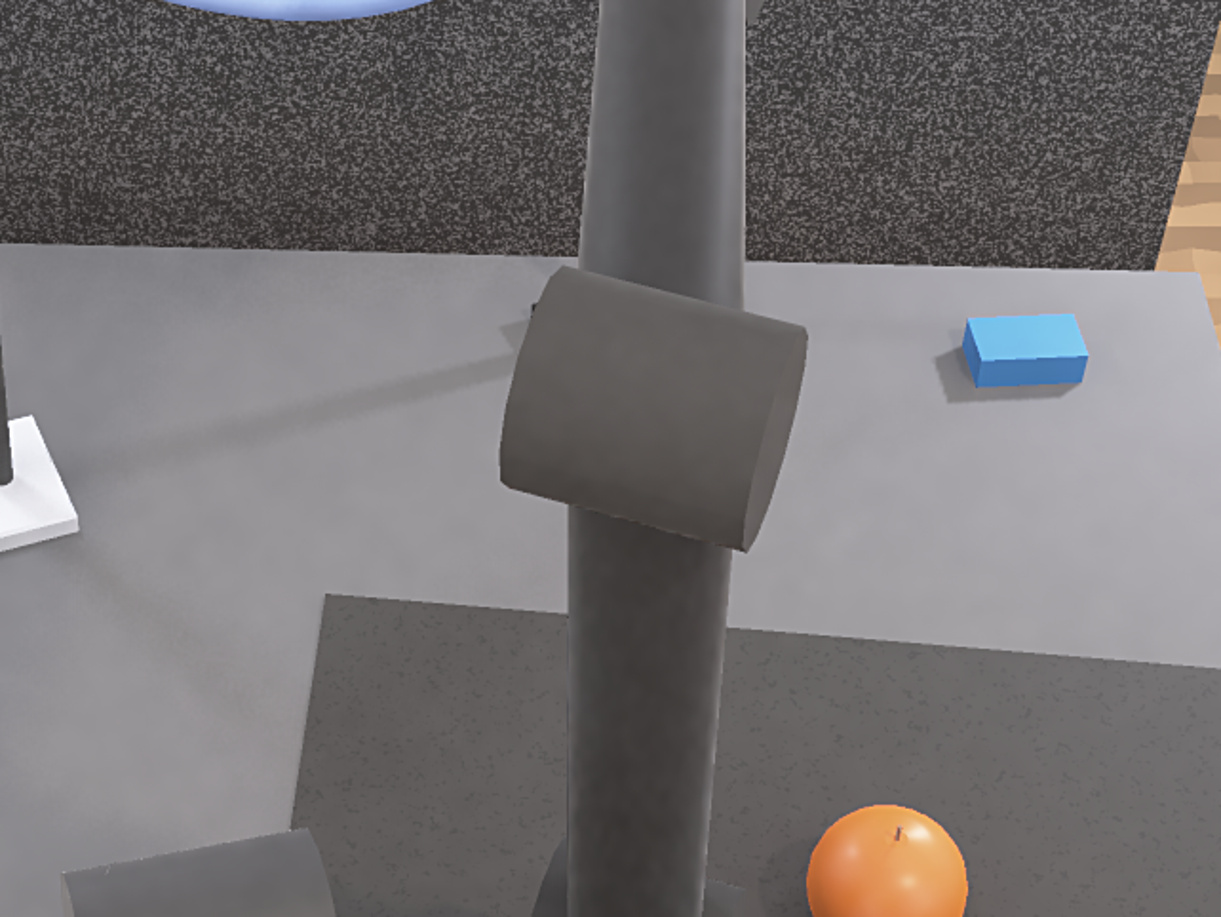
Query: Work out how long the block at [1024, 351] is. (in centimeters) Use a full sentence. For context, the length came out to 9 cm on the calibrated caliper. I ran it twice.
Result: Along its longest axis, the block at [1024, 351] measures 9 cm.
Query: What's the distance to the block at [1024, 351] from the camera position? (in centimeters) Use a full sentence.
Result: The camera is separated from the block at [1024, 351] by 228 cm.
